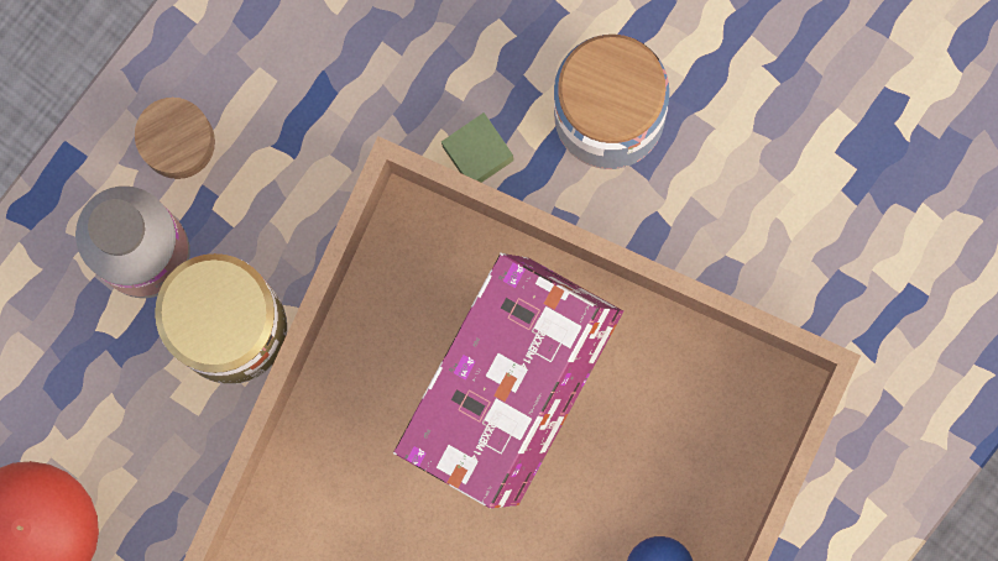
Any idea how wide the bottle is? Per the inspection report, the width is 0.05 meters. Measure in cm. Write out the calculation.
Physical span ~ 5.0 cm (from the question)
Answer: 5.0 cm
